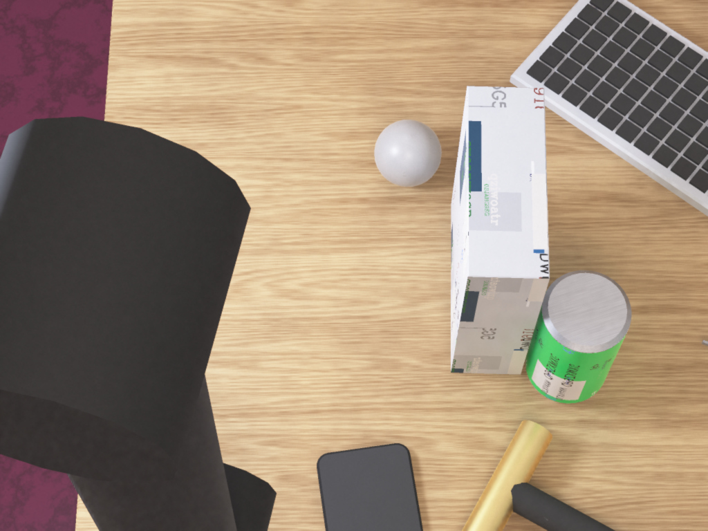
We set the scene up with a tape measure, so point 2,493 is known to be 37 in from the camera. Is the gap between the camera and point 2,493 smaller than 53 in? yes
